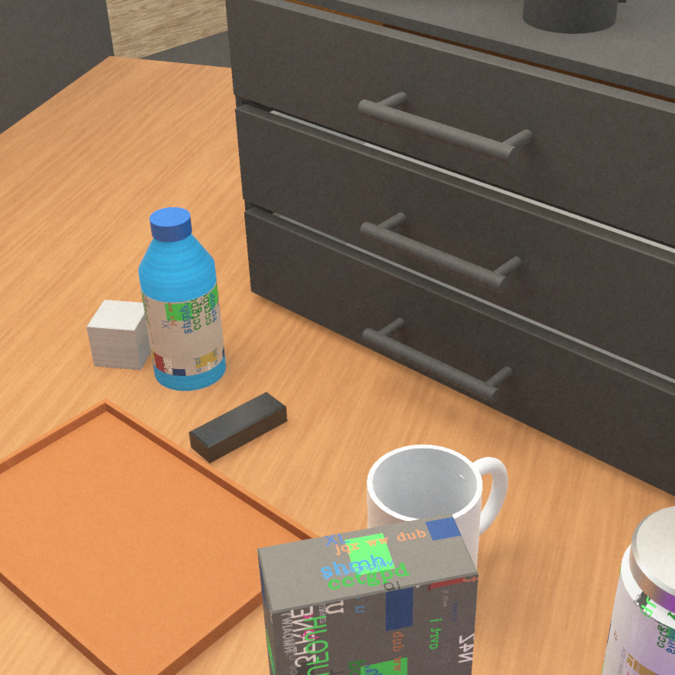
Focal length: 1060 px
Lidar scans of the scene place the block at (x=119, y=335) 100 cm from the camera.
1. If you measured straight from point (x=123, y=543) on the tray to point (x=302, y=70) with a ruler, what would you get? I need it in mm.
Straight line: 420 mm.
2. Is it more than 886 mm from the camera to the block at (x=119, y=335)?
Yes.
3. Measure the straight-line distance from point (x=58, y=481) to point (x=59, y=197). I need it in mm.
536 mm
